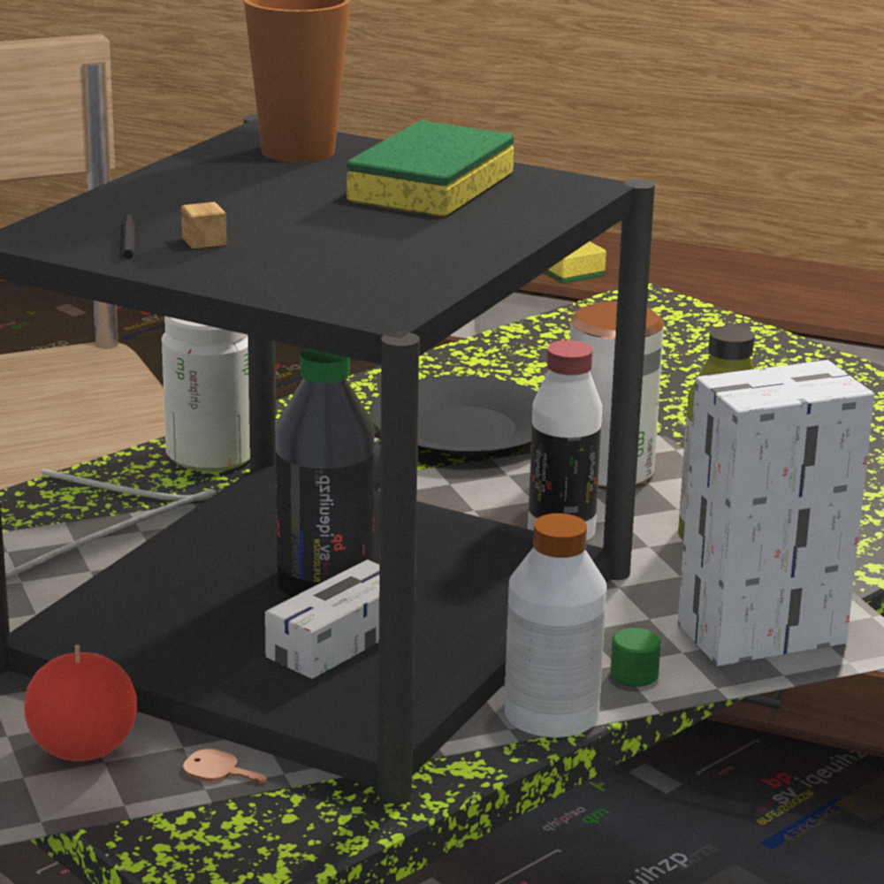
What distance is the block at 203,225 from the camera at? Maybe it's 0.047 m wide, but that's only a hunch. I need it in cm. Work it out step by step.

Real size ≈ 2.4 cm
Edges: (182, 226), (226, 224)
Apparent size = √((226 − 182)² + (226 − 224)²) = 44 px
Focal length ≈ 2150 px
Distance = focal length × real size / apparent size = 2150 × 2.4 / 44 = 117.3 cm
